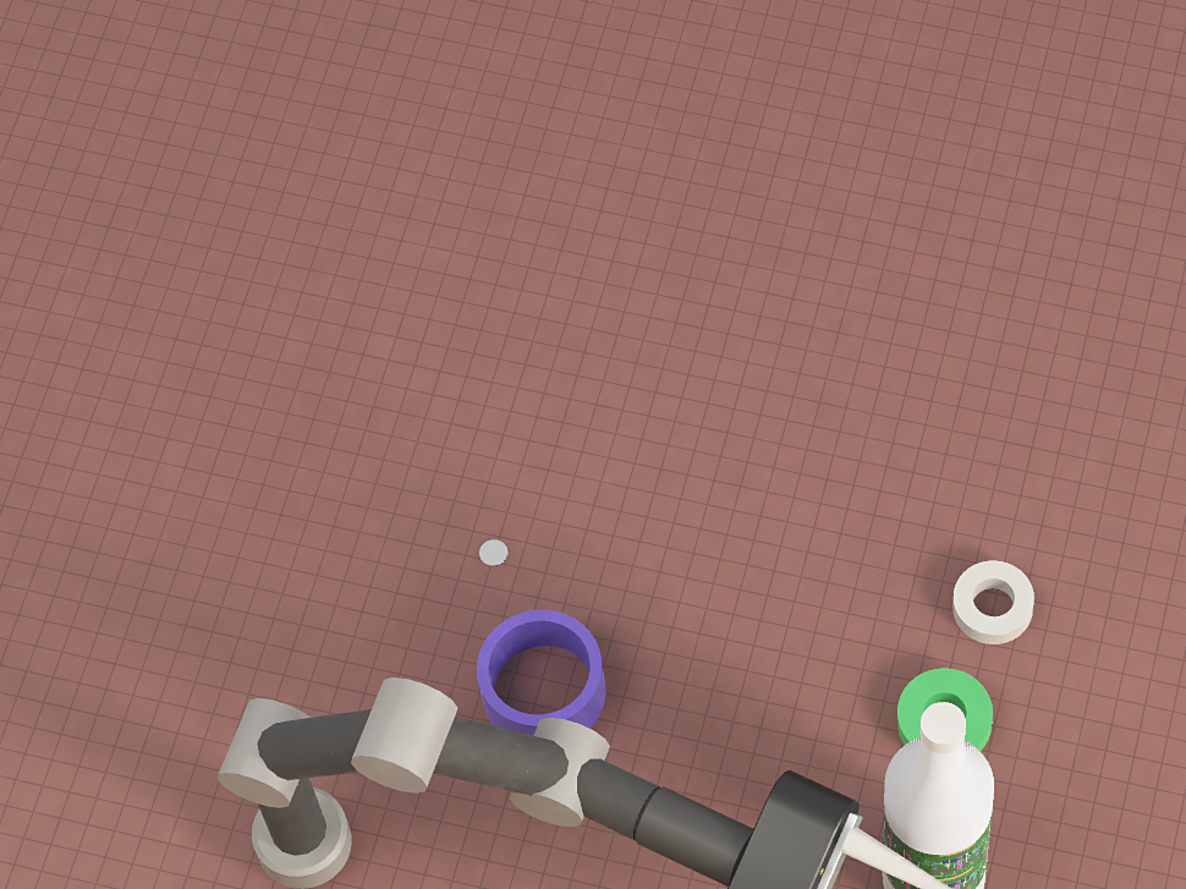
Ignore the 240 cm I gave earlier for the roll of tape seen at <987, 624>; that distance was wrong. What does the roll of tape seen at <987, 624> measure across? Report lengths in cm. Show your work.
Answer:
Depth ≈ 274.3 cm
Edge pixels: (953, 602), (1032, 602)
Span in pixels = 1032 - 953 = 79 px
Focal length ≈ 3610 px
Actual span = depth × span in pixels / focal length = 274.3 × 79 / 3610 = 6.0 cm
